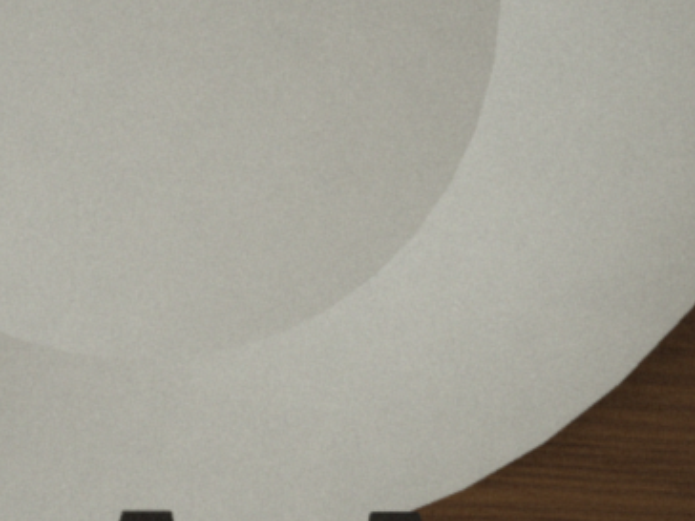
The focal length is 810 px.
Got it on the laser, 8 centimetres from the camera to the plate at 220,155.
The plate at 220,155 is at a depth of 8 centimetres.
